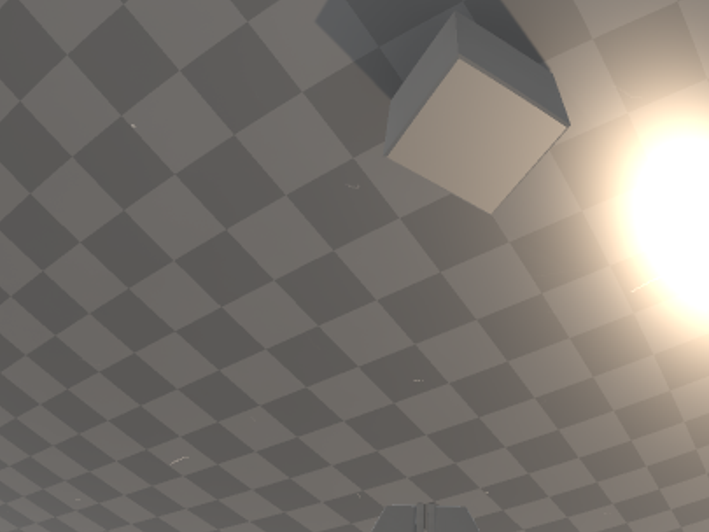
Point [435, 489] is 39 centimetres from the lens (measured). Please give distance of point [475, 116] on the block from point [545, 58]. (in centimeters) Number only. 4.8
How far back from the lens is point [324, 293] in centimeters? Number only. 29.4
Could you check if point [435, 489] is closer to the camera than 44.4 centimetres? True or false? True
